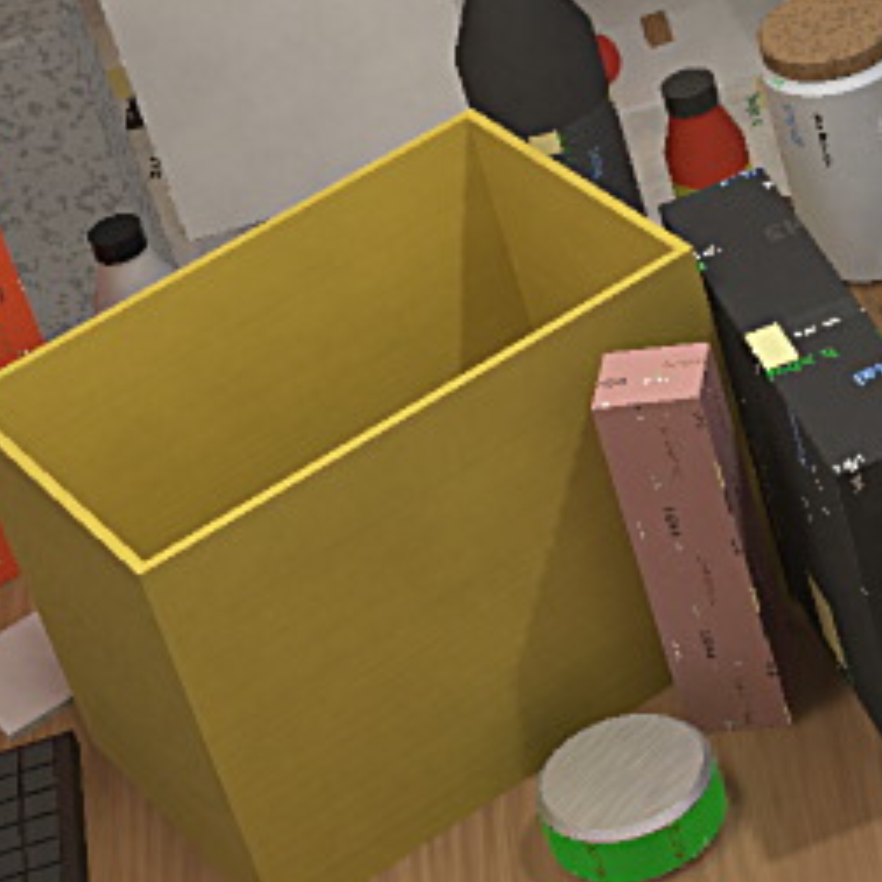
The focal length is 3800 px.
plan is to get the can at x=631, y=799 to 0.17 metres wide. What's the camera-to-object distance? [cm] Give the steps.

Actual size: about 8.3 cm
Edges: (544, 828), (717, 770)
Size in pixels = sqrt((717 - 544)^2 + (828 - 770)^2) = 182 px
Depth = focal length * actual size / size in pixels = 3800 * 8.3 / 182 = 173.3 cm
